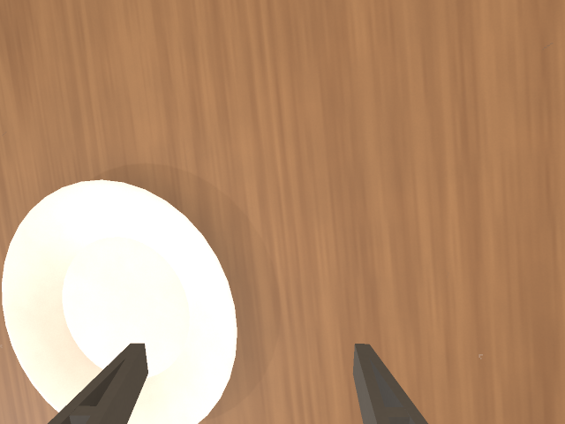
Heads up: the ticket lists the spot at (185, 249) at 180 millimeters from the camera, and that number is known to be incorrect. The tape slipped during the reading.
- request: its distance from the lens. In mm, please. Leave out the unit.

252

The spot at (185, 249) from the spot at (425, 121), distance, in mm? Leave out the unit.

154

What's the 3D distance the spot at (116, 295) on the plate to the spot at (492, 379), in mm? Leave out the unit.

233

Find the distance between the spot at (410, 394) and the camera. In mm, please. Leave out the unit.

239

